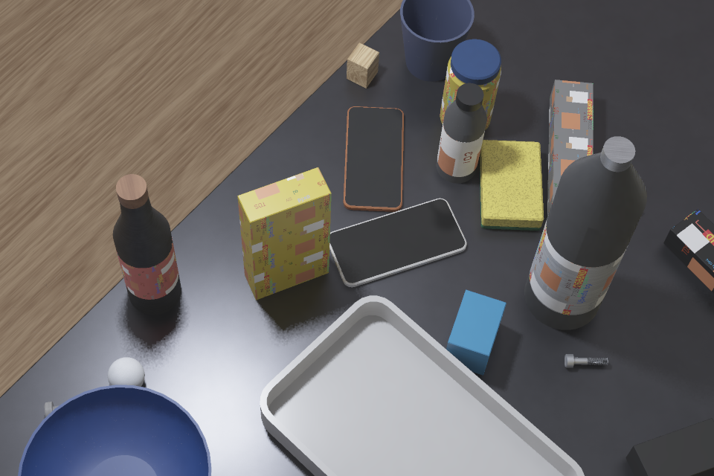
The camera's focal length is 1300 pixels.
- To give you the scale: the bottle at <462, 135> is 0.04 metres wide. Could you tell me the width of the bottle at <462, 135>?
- 0.04 metres
